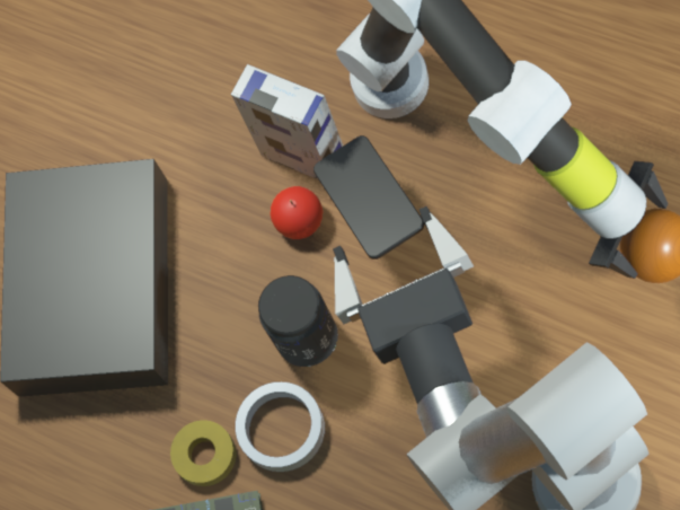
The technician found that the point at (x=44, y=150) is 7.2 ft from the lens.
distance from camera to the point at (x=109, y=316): 6.7 ft.
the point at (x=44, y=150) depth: 7.2 ft.
